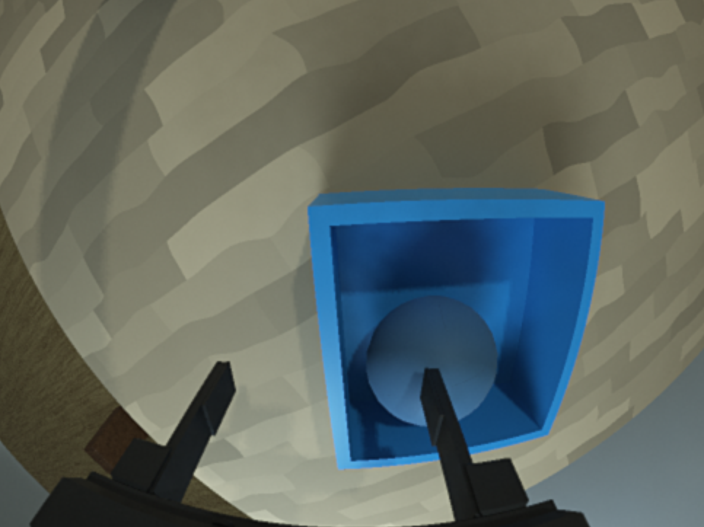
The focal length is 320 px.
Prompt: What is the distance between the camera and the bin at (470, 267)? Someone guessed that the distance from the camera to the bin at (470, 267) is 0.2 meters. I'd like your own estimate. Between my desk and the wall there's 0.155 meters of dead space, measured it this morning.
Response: Around 0.18 meters.

